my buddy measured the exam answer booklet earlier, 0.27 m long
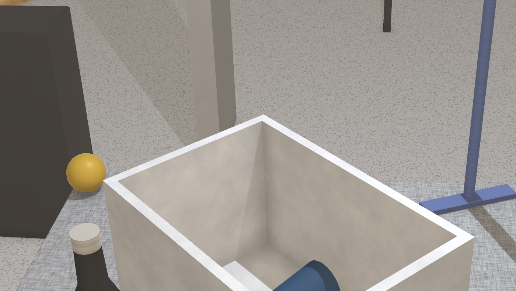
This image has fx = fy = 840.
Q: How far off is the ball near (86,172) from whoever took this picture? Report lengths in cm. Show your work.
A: Real size ≈ 6.6 cm
Opposite edges: (66, 172), (105, 172)
Apparent size = 105 - 66 = 39 px
Depth = focal length * real size / apparent size = 840 * 6.6 / 39 = 142.2 cm
